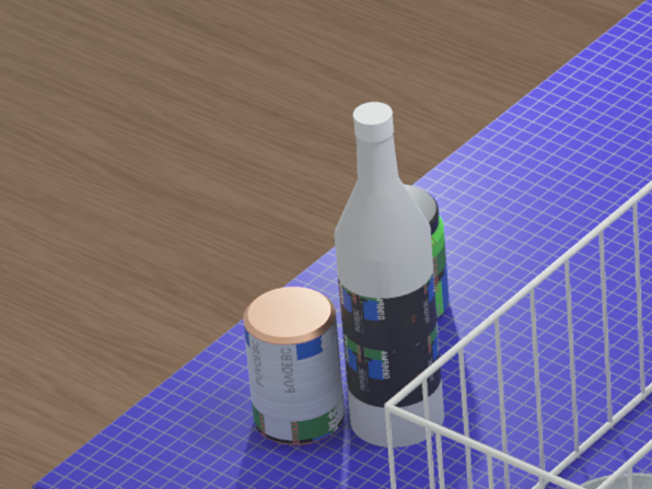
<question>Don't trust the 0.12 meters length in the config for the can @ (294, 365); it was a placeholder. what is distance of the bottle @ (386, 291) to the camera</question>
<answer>4.08 meters</answer>
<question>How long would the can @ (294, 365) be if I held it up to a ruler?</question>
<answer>0.13 meters</answer>
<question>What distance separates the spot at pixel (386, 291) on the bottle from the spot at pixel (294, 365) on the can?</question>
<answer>0.11 meters</answer>
